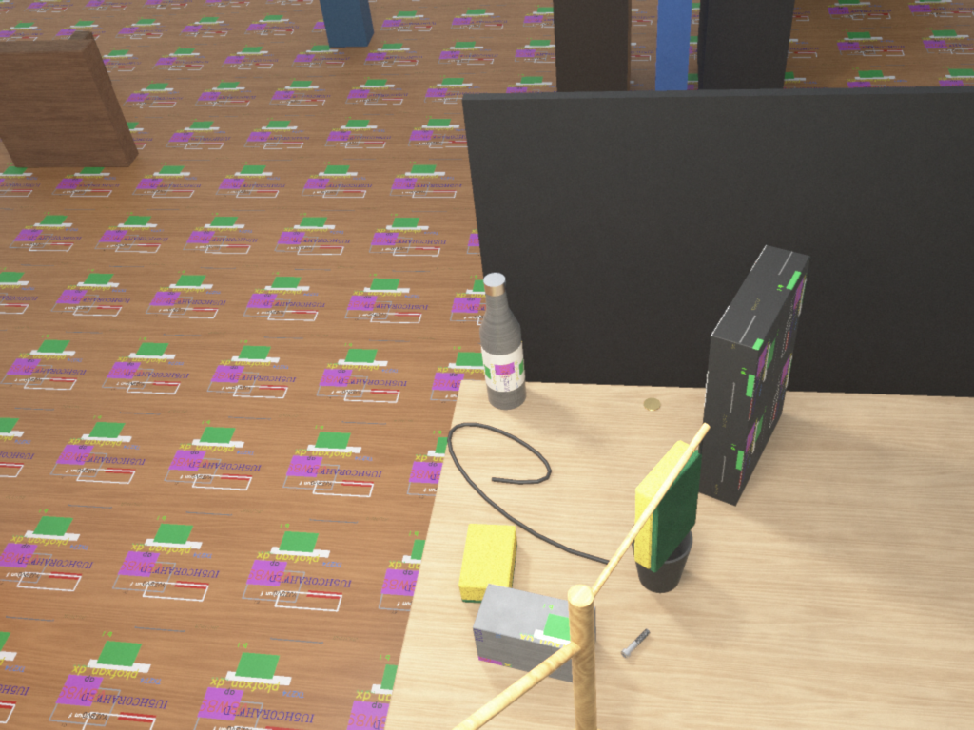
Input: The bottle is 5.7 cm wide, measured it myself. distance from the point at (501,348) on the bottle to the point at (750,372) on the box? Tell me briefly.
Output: 38.1 cm
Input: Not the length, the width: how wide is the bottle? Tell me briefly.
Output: 5.7 cm wide.
